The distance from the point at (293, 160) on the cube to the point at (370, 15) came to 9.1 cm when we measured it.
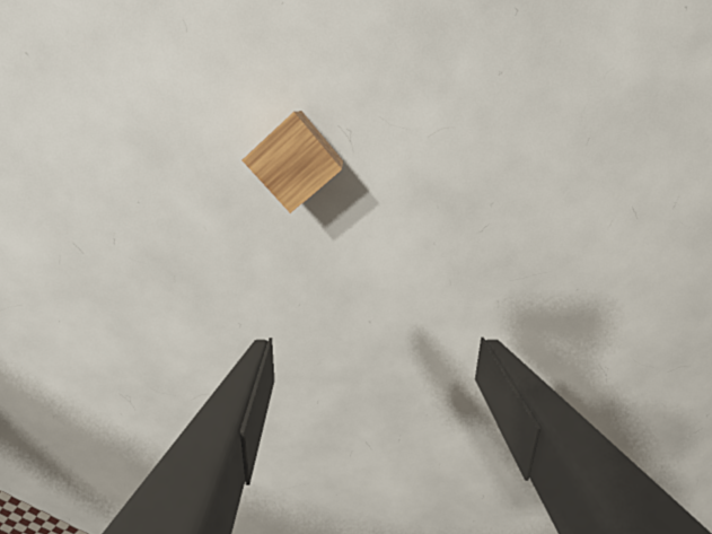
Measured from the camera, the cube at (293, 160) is 21.6 cm away.
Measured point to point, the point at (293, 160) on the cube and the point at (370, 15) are 9.1 cm apart.
